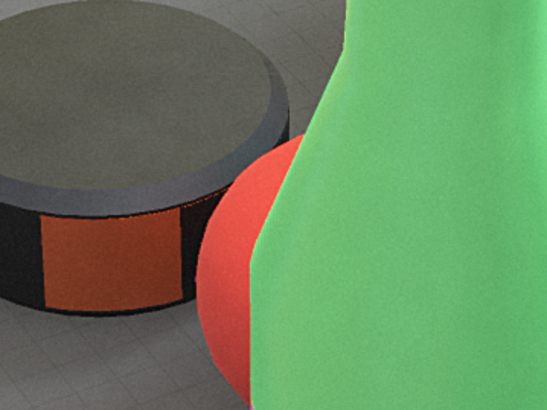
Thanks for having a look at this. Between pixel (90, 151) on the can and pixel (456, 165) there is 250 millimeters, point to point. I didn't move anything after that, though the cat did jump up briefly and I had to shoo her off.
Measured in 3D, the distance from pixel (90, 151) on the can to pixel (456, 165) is 250 millimeters.
